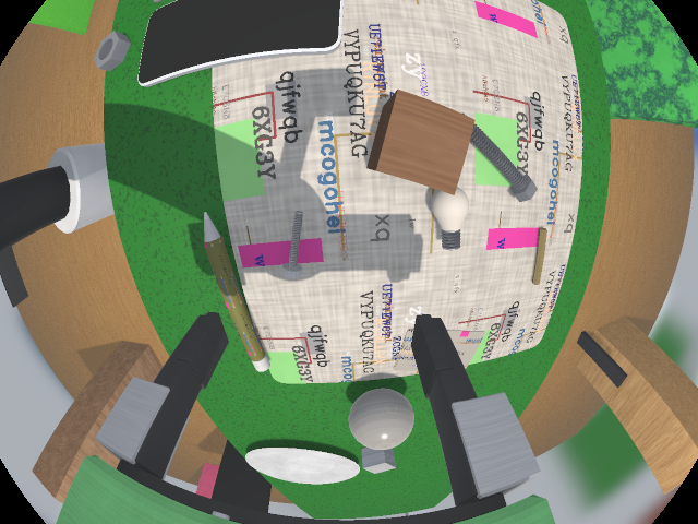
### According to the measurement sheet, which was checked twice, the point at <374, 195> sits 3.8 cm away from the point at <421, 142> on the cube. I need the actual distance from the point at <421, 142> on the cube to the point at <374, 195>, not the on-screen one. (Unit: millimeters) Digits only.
38

